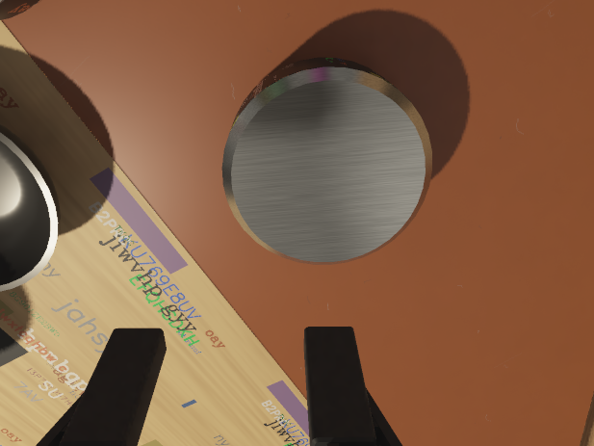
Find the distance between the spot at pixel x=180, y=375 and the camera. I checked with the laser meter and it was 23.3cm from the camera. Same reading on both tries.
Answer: 23.3cm
